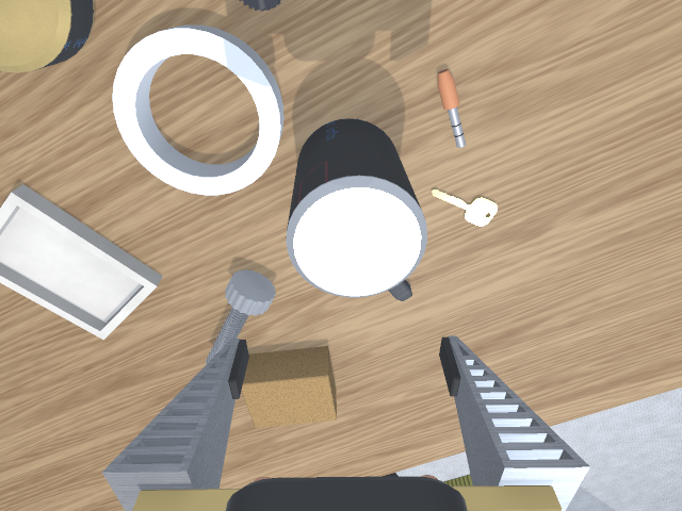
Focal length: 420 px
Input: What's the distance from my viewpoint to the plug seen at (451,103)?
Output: 27.4 cm
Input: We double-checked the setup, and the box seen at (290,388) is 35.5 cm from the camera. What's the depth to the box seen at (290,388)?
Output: 35.5 cm
